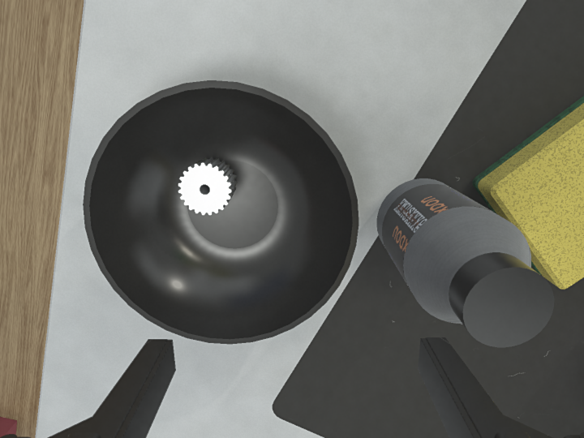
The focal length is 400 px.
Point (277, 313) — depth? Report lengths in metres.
0.213
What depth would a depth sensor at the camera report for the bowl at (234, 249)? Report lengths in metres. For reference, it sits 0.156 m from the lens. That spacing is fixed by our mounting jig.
0.156
